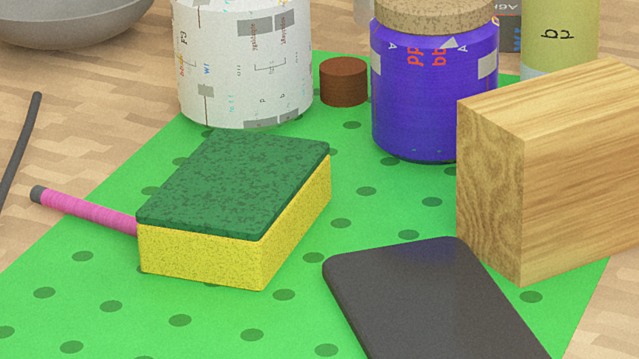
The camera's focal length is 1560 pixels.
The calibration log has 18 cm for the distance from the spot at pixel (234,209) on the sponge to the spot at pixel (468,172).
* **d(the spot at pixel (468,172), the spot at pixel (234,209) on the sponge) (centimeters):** 18
